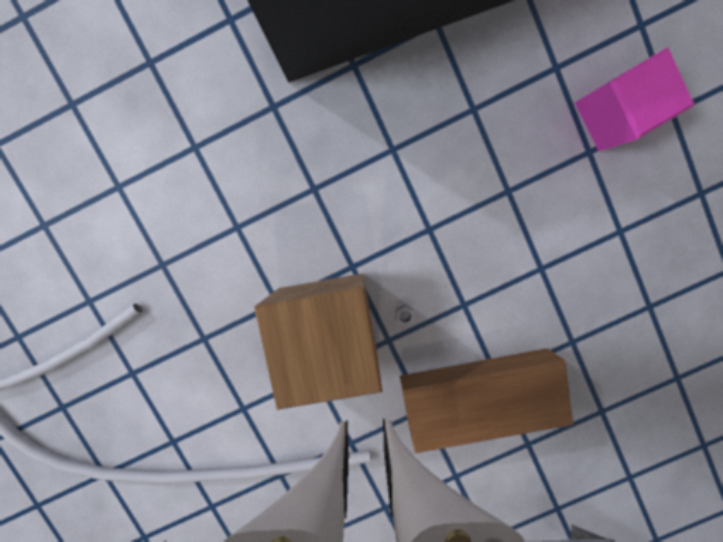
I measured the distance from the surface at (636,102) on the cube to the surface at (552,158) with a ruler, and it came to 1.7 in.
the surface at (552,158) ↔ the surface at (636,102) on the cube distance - 1.7 in
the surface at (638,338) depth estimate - 8.5 in
